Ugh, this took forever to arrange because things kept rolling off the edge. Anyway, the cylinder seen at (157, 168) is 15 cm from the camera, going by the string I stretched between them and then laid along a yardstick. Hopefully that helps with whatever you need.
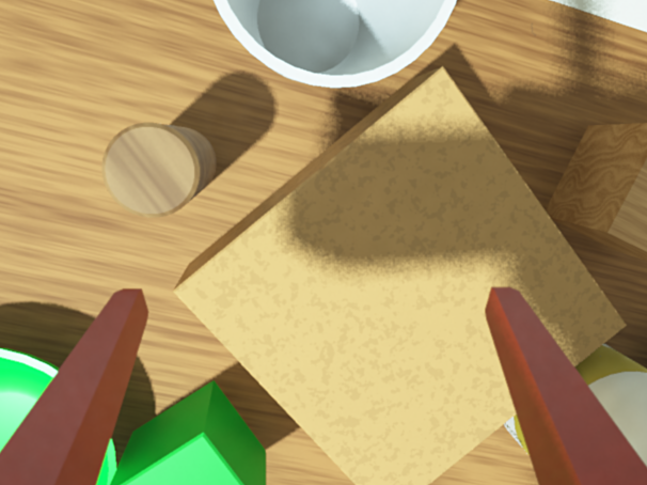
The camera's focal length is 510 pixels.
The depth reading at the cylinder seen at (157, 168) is 15 cm.
